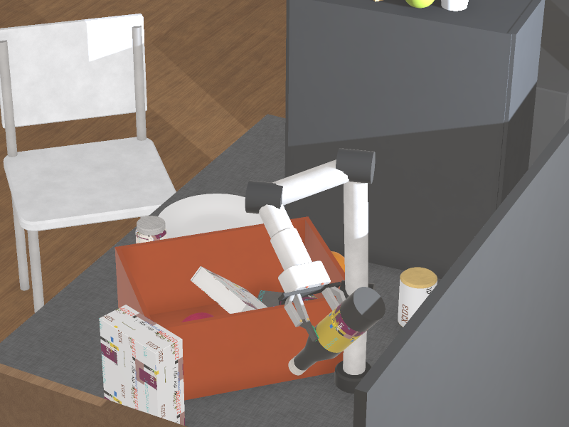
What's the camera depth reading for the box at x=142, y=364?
~2.75 meters
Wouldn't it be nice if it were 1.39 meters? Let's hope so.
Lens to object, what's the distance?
~2.75 meters
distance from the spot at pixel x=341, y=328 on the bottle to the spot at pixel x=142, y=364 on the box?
~0.44 meters
